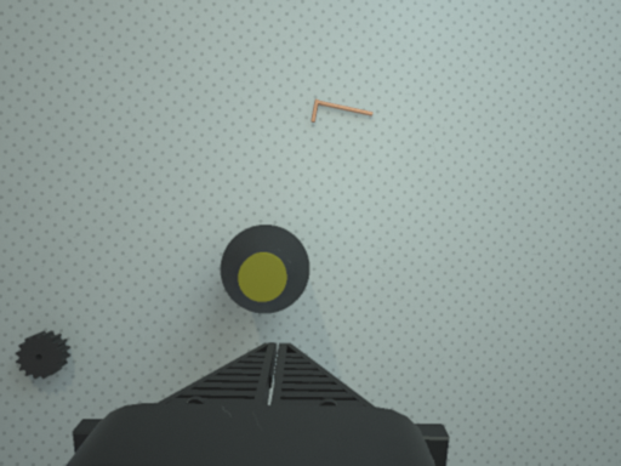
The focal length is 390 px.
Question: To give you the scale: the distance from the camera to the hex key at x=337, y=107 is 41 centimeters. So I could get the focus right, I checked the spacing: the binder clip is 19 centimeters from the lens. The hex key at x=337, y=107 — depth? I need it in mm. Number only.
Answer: 410

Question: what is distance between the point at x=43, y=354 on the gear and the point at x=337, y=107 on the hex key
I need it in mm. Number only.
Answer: 386

